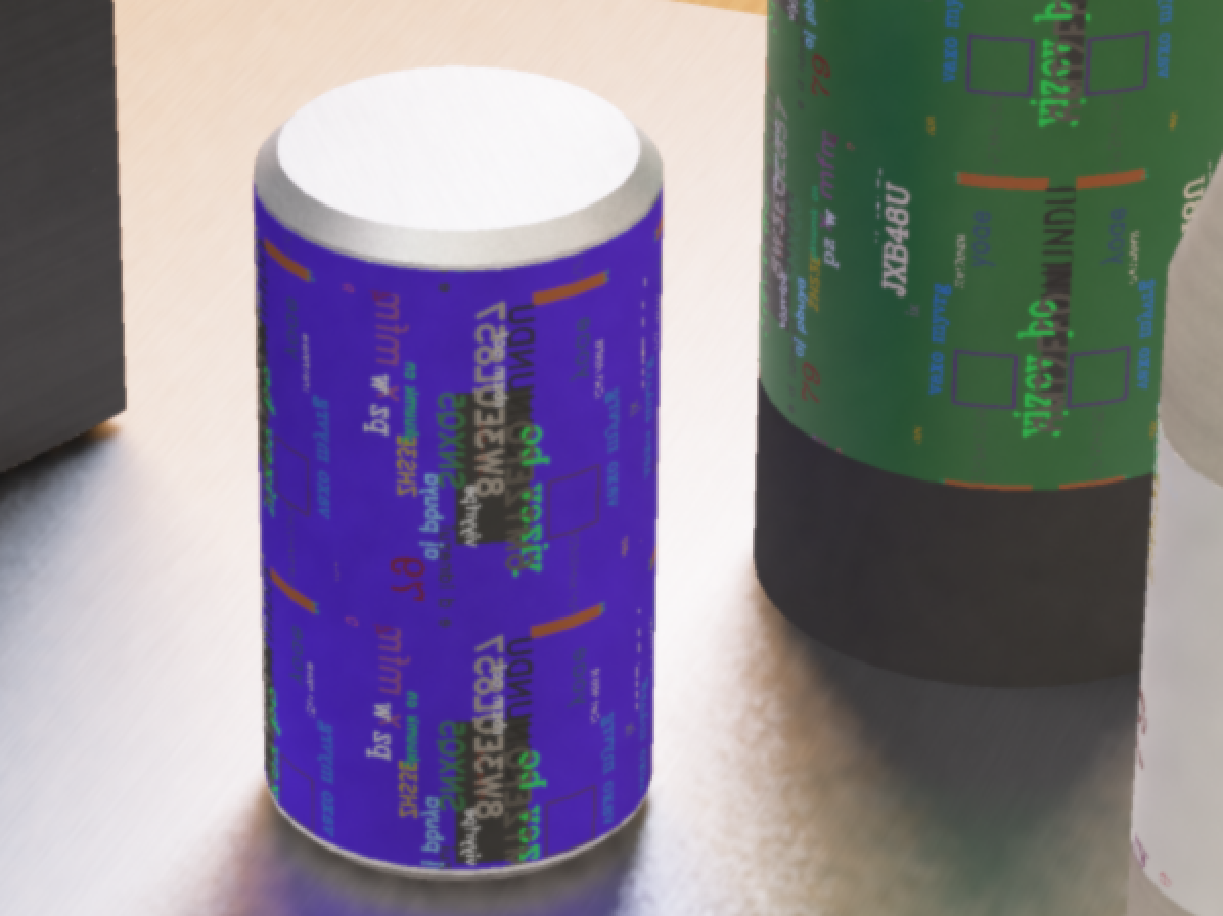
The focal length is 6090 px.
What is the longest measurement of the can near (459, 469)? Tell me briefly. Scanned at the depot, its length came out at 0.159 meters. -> 0.159 meters end to end.
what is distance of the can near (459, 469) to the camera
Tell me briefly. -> 1.15 meters from the camera.
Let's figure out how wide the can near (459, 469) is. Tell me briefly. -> 0.077 meters wide.
